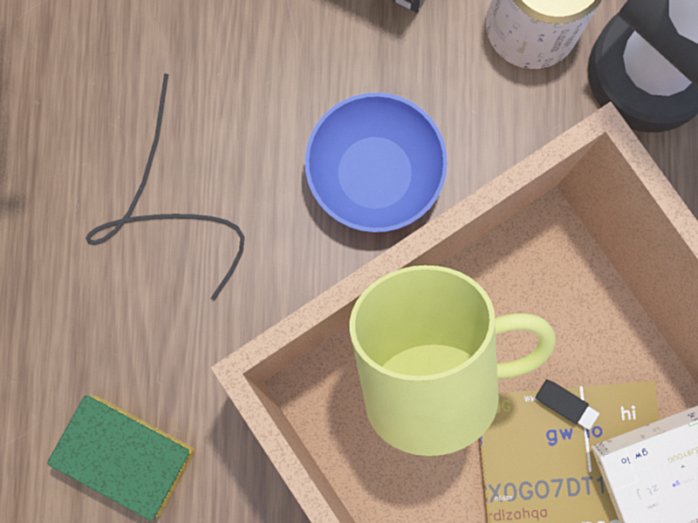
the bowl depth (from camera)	861 millimetres.
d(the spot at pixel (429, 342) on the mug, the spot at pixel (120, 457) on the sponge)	245 millimetres.
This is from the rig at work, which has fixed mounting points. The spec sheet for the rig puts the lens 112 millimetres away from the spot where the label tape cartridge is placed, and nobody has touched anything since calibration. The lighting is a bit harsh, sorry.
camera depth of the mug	736 millimetres.
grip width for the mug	111 millimetres.
